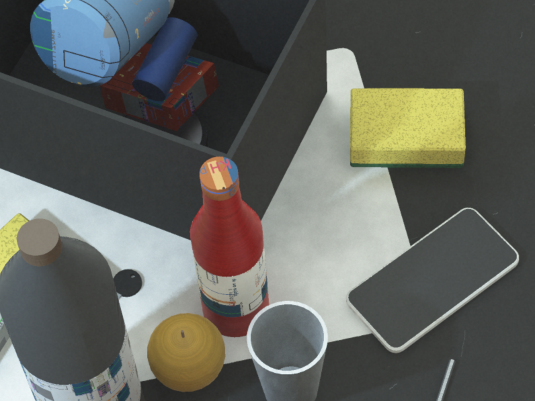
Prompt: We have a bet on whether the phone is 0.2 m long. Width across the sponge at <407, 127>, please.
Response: 0.07 m

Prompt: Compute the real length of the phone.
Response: 0.15 m

